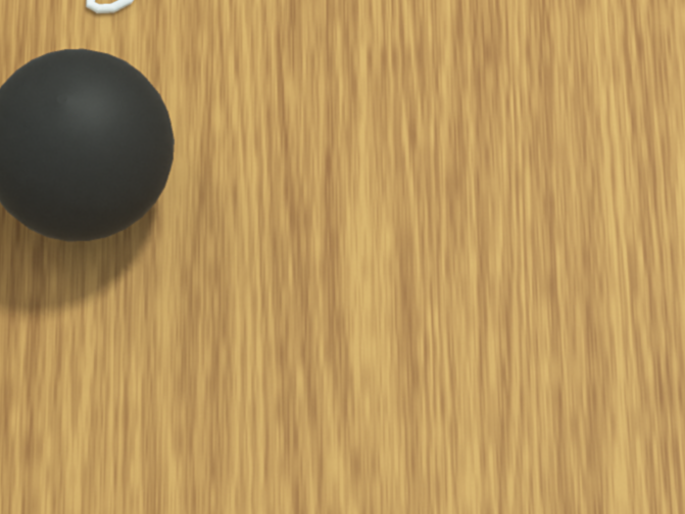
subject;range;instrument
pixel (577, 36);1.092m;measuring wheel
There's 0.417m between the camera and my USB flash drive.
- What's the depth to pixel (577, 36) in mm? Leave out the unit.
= 1092
